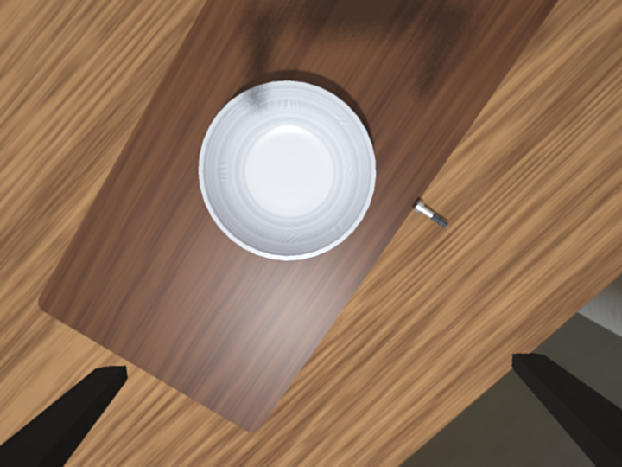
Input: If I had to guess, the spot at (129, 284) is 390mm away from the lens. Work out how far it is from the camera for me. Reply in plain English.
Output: Its depth is about 350mm.
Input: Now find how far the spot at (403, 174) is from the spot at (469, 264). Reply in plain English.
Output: It comes to 95mm.
